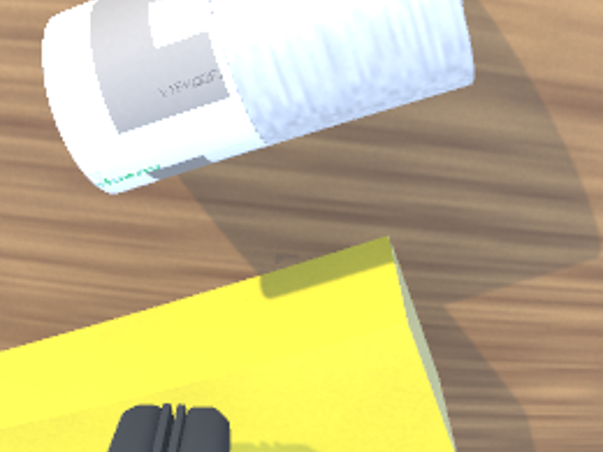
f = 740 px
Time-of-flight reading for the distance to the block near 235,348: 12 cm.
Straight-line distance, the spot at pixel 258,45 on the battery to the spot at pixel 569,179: 7 cm.
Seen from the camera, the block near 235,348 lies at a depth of 12 cm.
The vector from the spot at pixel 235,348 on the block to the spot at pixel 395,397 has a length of 3 cm.
